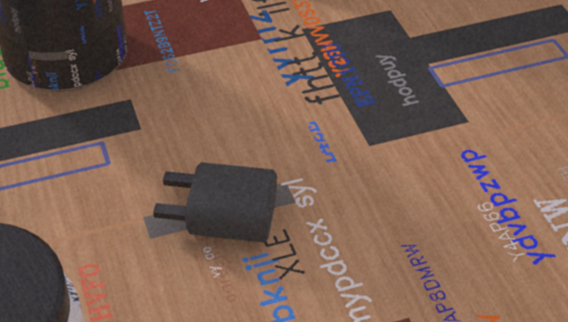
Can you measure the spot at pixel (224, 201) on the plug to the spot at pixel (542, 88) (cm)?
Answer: 20.8 cm
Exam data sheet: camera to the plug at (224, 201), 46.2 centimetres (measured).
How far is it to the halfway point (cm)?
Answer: 23.1 cm
